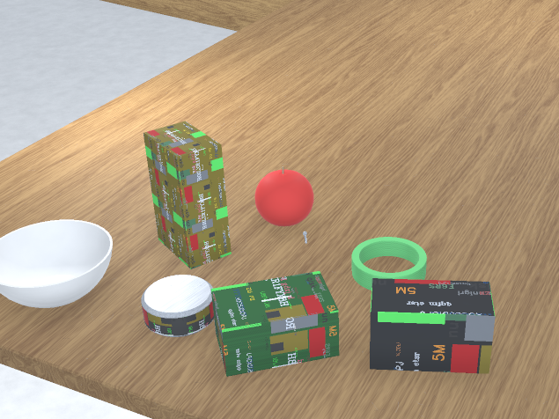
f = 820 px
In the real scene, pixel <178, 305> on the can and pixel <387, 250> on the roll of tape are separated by 29 centimeters, point to point.
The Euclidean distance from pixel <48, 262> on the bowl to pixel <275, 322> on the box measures 37 centimeters.
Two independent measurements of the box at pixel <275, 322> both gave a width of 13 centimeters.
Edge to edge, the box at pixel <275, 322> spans 13 centimeters.
